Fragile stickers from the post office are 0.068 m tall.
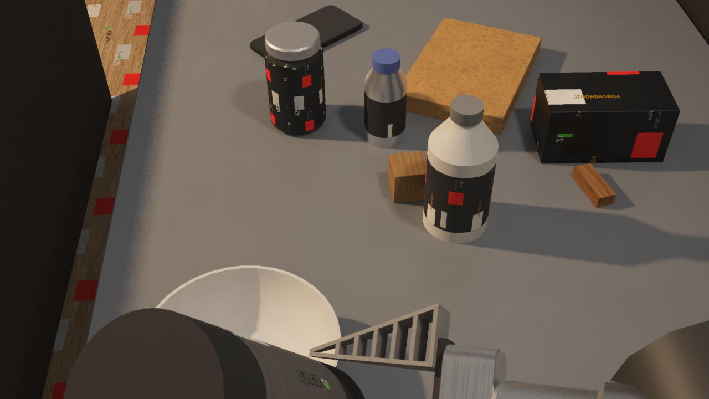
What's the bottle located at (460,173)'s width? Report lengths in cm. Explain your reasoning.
Distance ≈ 74.6 cm
Edges: (426, 165), (495, 172)
Size in the image = √((495 − 426)² + (172 − 165)²) = 69 px
Focal length ≈ 800 px
Actual size = distance × size in the image / focal length = 74.6 × 69 / 800 = 6.4 cm
